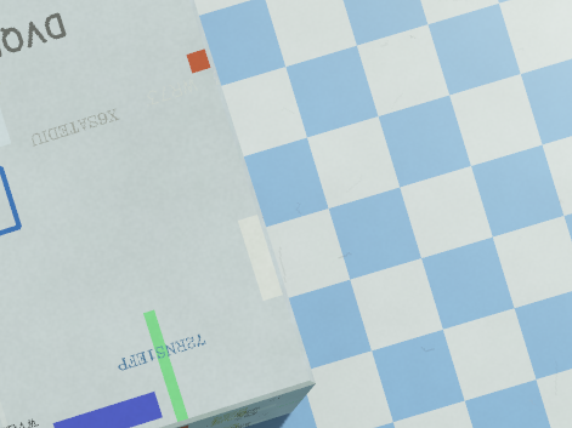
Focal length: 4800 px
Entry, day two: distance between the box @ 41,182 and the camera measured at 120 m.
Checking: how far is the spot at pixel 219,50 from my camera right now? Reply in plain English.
Approximately 0.971 m.
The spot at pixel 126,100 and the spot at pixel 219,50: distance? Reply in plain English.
Looks like 0.163 m.
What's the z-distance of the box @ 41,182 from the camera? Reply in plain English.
120 m can't be right. It looks like about 0.808 m.
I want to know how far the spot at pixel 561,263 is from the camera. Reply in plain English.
Estimated at 0.97 m.
